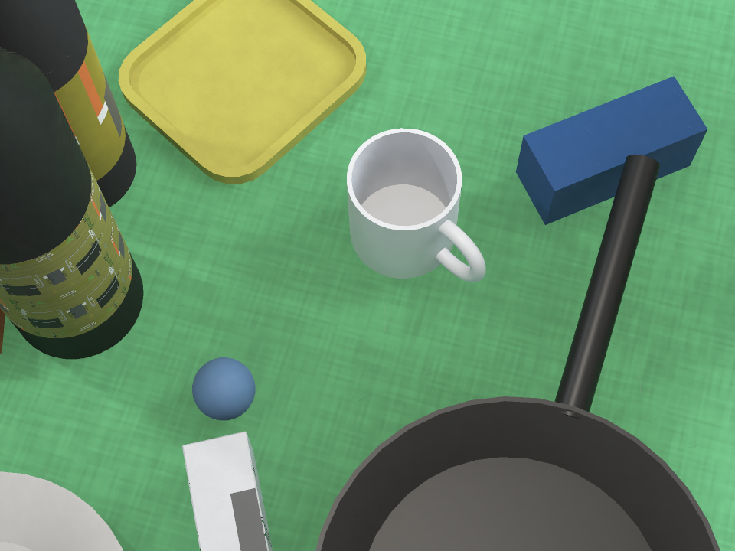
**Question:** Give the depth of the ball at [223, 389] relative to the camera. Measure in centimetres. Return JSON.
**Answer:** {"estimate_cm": 73.9}

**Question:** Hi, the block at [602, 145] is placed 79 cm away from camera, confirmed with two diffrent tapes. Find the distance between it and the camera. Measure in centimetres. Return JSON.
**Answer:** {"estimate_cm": 79}

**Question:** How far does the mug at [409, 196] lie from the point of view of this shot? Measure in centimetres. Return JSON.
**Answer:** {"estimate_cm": 83}

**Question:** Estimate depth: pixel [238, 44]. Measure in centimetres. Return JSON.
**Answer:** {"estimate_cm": 88.2}

